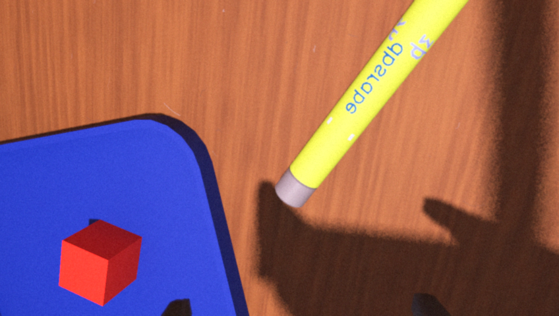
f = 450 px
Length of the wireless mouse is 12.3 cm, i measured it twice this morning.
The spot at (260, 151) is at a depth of 20.2 cm.
